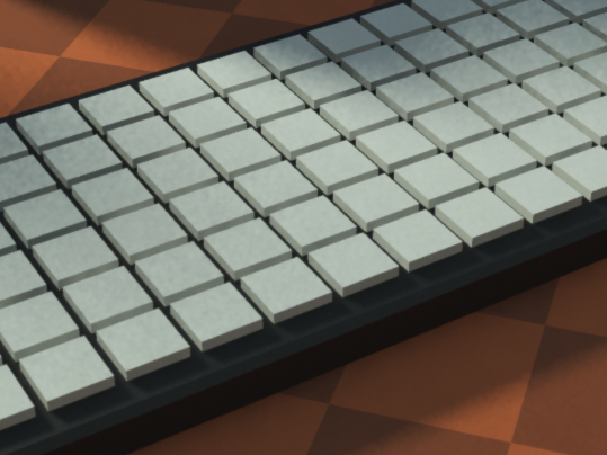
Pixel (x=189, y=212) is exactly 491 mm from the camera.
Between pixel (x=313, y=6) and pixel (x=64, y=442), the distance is 284 mm.
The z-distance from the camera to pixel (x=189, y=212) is 491 mm.
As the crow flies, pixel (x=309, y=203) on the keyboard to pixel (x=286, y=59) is 93 mm.
